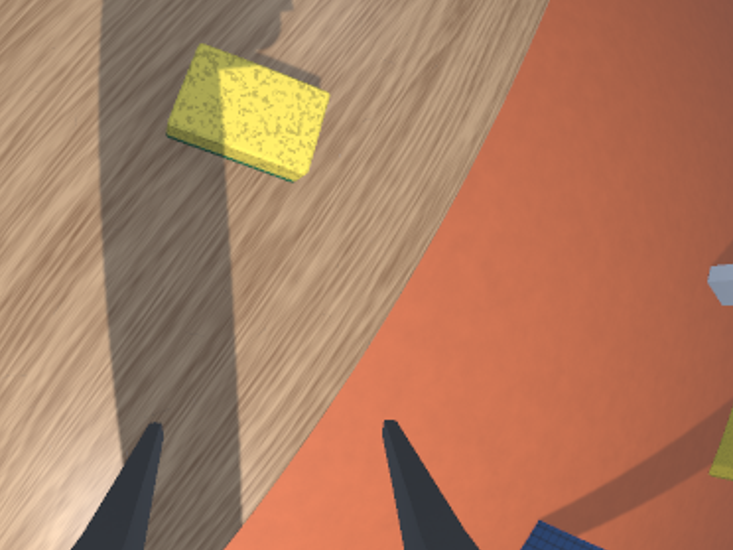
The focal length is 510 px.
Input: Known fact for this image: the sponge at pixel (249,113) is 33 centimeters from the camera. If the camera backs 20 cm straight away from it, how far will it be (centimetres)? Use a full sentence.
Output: That comes to 53 cm.
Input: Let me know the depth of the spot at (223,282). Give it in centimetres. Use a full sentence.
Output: The range from the camera to the spot at (223,282) is 35.2 cm.
